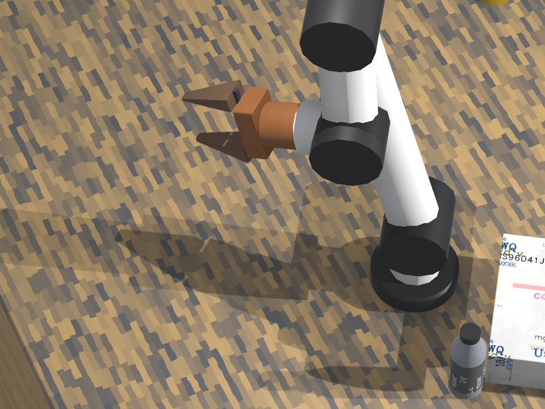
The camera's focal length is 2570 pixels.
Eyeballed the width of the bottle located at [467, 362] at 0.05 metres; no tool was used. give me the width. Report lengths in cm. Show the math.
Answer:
Distance from the camera ~ 367.7 cm
Edges: (450, 359), (485, 362)
Apparent size = sqrt((485 - 450)**2 + (362 - 359)**2) = 35 px
True size = distance from the camera * apparent size / focal length = 367.7 * 35 / 2570 = 5.0 cm
